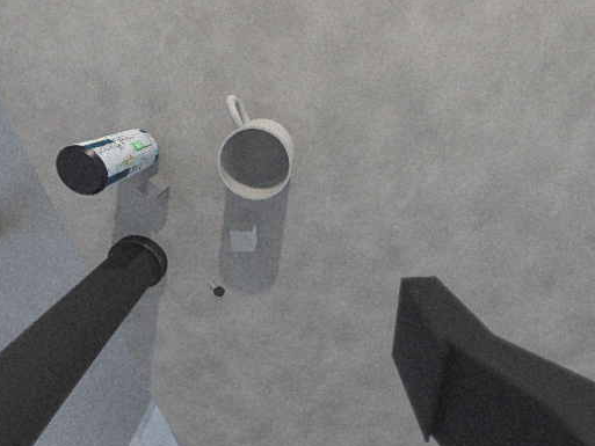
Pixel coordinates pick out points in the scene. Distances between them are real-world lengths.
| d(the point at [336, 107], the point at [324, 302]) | 31.3 centimeters. |
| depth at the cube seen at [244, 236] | 45.4 centimeters. |
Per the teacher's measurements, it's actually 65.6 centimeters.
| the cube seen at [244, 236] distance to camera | 65.6 centimeters. |
